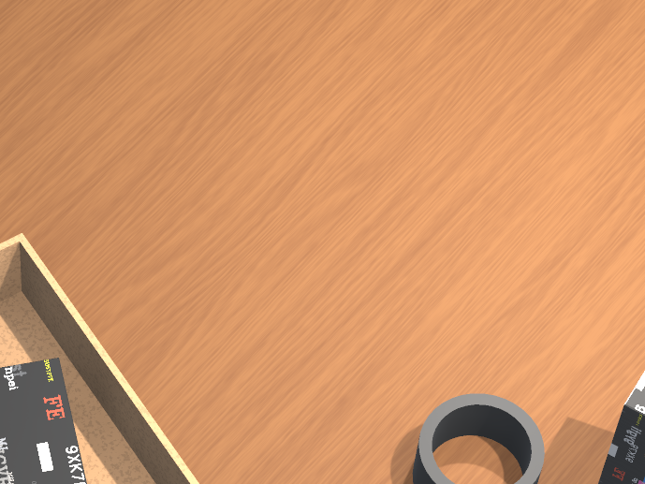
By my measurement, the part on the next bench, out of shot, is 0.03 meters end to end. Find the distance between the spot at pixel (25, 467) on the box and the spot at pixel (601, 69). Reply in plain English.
Roughly 0.65 meters.

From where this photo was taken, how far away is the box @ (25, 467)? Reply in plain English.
Somewhere near 1.97 meters.

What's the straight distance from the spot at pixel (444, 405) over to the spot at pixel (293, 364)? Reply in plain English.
0.14 meters or so.

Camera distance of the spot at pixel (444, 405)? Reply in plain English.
Its depth is about 2.05 meters.

